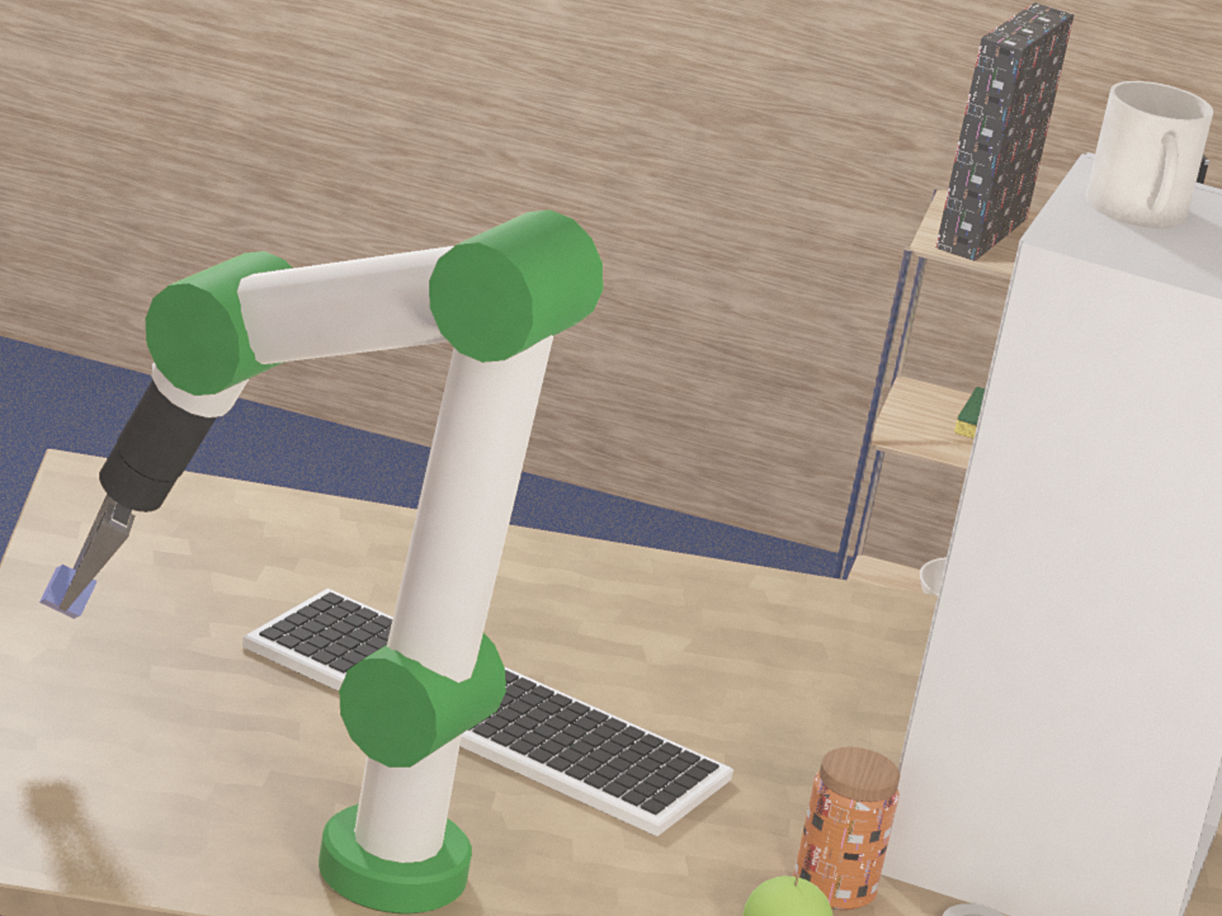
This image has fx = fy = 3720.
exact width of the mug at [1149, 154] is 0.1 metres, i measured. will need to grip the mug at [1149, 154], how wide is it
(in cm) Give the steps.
True size = 10.0 cm (your figure)
No estimate is needed, so the answer is 10.0 cm.
